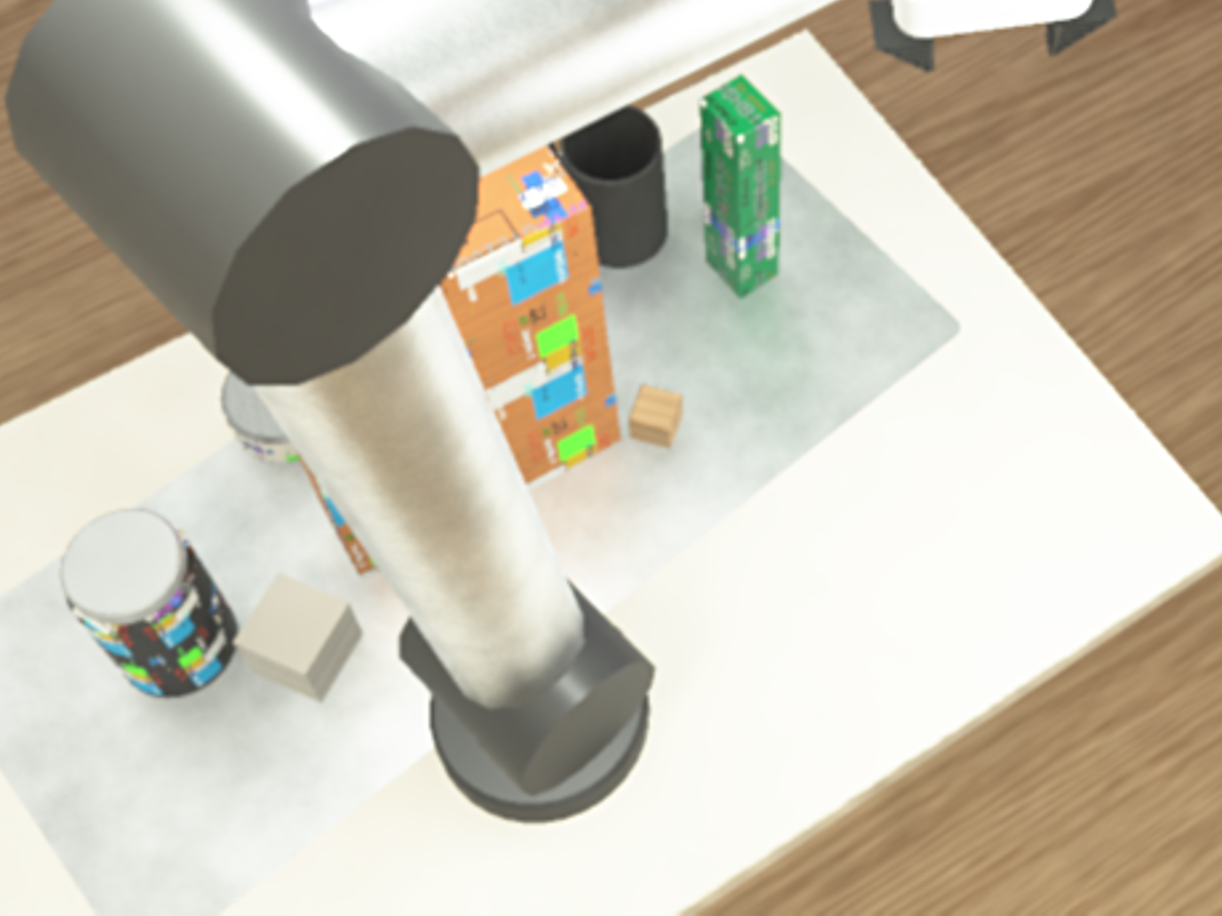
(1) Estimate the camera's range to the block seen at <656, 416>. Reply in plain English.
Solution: Roughly 1268 millimetres from the viewpoint.
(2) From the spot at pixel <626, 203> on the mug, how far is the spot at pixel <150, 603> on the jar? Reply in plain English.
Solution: I'd say 424 millimetres.
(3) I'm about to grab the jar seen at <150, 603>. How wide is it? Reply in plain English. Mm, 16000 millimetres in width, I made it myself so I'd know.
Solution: I think there's been a mix-up: it looks like 76 millimetres, not 16000 millimetres.
